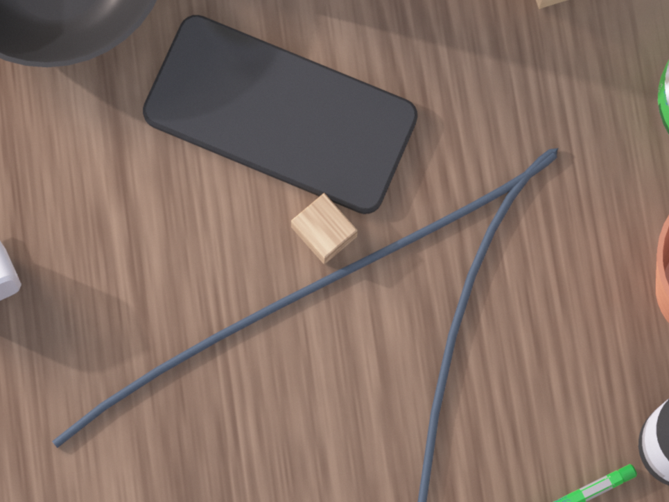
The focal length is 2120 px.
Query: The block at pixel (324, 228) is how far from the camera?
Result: 1.22 m
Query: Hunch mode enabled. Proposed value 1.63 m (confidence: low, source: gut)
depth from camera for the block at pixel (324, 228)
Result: 1.22 m
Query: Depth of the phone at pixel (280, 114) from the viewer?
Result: 1.25 m
